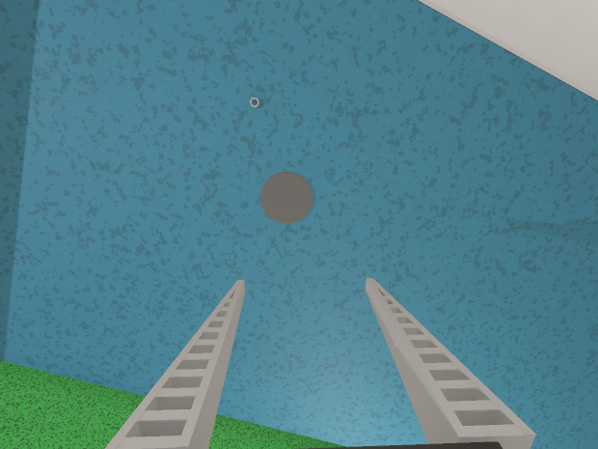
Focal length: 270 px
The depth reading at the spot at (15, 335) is 528 millimetres.
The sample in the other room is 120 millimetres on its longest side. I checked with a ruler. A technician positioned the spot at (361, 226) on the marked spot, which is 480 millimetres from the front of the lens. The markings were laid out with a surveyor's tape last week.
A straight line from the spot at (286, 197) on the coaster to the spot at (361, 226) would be 141 millimetres long.
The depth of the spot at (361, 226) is 480 millimetres.
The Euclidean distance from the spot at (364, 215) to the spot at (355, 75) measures 219 millimetres.
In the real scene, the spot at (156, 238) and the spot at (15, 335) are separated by 360 millimetres, point to point.
